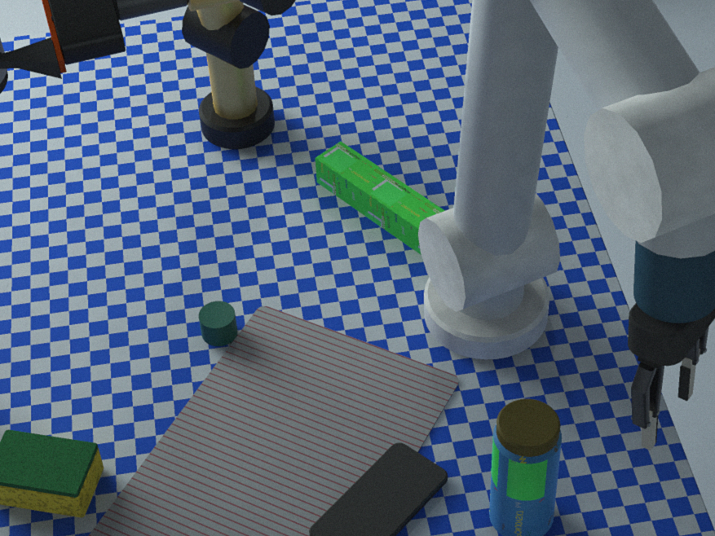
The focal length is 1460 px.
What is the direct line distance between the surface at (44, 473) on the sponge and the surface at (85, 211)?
About 0.41 m, straight-line.
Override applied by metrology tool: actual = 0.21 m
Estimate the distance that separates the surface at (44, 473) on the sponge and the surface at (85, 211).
Based on your figure, 0.21 m.
